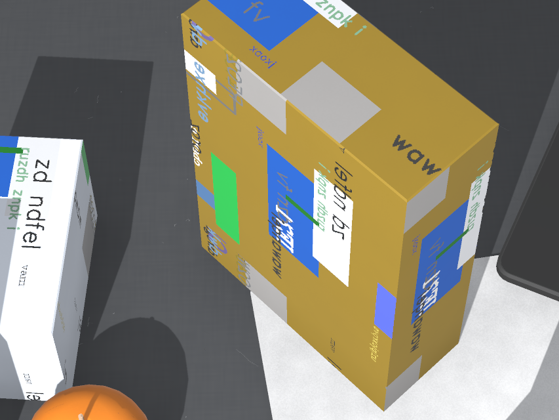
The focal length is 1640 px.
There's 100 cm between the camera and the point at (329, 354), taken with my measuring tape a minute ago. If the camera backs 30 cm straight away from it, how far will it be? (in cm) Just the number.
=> 130
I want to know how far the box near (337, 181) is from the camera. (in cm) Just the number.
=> 83.7
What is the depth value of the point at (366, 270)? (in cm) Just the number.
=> 87.9
